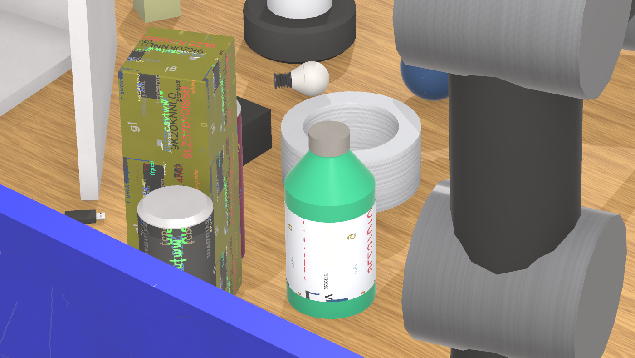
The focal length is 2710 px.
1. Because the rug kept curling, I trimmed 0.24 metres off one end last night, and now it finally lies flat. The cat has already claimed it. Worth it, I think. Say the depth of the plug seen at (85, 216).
Its depth is about 2.11 metres.
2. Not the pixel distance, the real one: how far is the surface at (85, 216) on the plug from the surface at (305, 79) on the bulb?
Straight line: 0.25 metres.
